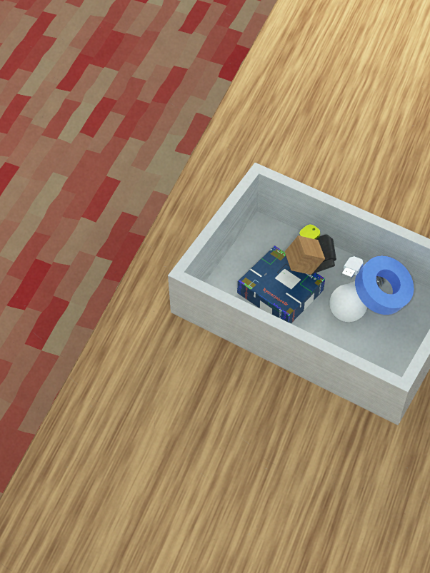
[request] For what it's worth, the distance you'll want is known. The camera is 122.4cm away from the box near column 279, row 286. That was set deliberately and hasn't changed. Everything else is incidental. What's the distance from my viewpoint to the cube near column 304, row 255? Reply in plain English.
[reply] It's 118.5cm away.
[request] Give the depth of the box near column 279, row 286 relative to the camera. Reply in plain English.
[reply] It's 122.4cm away.
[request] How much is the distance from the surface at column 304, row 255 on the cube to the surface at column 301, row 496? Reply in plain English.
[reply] 27.5cm
